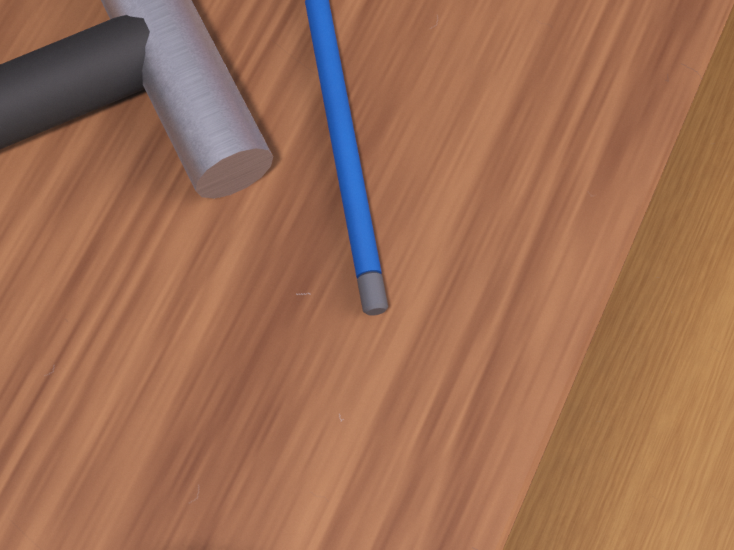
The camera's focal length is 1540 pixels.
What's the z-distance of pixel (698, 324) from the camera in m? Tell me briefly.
Measured from the camera, pixel (698, 324) is 1.448 meters away.
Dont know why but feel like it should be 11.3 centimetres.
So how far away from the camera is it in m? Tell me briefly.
Measured from the camera, pixel (698, 324) is 1.448 meters away.
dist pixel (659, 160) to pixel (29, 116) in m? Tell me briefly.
In the real scene, pixel (659, 160) and pixel (29, 116) are separated by 0.204 meters, point to point.
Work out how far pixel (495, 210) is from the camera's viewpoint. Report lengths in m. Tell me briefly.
Pixel (495, 210) sits 0.497 meters from the camera.
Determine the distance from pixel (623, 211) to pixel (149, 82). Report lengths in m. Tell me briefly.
Straight-line distance, pixel (623, 211) to pixel (149, 82): 0.158 meters.
